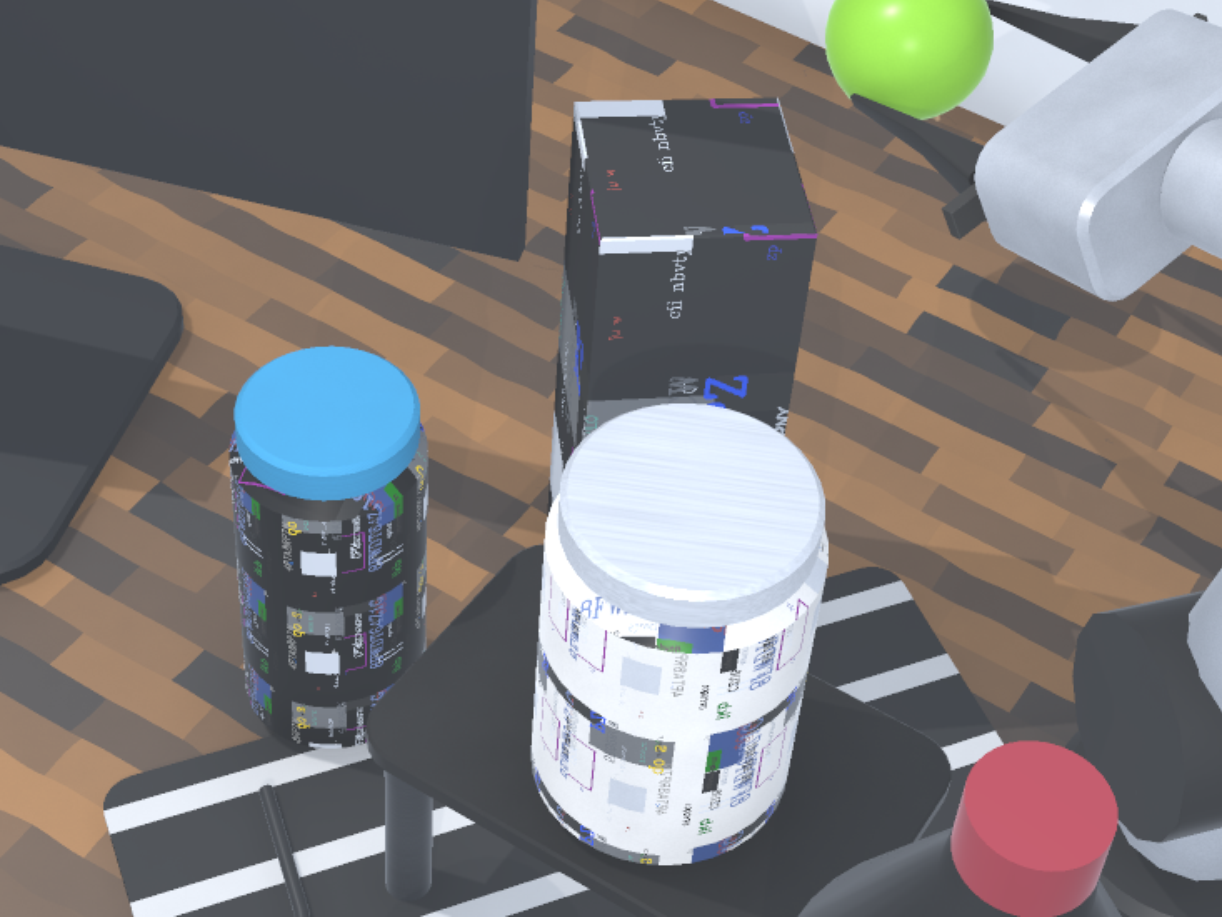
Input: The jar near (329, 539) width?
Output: 61 millimetres
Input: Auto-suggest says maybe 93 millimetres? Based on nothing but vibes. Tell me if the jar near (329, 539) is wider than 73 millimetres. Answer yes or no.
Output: no
